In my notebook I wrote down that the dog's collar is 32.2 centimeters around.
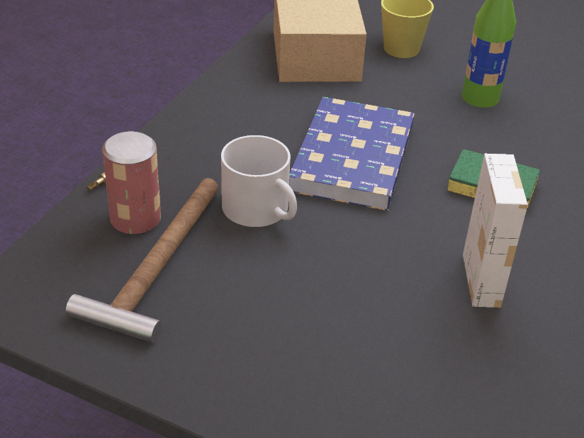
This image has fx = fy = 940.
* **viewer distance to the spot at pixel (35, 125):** 255.3 centimeters
